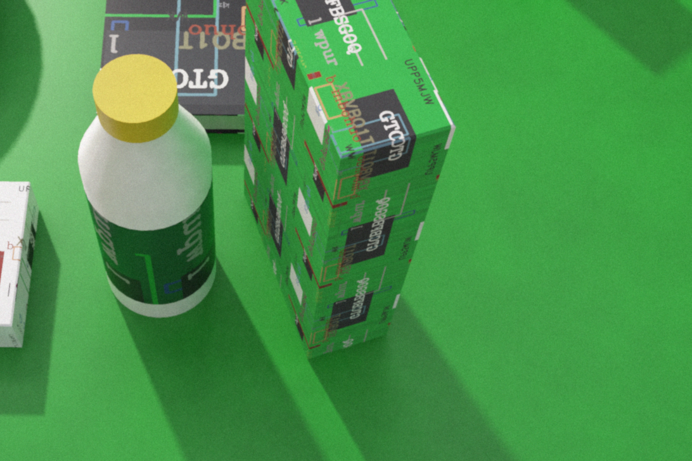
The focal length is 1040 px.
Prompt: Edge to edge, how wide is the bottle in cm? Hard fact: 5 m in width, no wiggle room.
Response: 5 m can't be right. It looks like about 5 cm.

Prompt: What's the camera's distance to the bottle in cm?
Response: 39.1 cm

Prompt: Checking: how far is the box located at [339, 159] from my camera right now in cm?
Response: 32.5 cm

